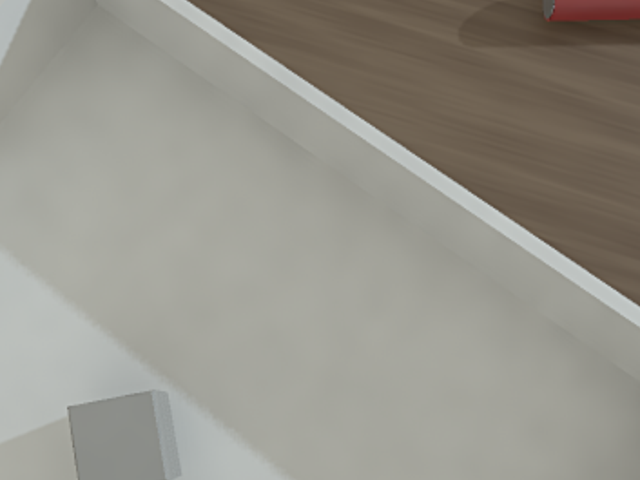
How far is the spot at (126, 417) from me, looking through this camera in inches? 11.1
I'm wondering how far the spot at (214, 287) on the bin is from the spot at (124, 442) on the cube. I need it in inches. 2.8
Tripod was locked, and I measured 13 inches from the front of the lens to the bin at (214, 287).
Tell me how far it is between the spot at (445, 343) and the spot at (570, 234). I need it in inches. 2.6
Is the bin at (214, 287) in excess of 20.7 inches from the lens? no
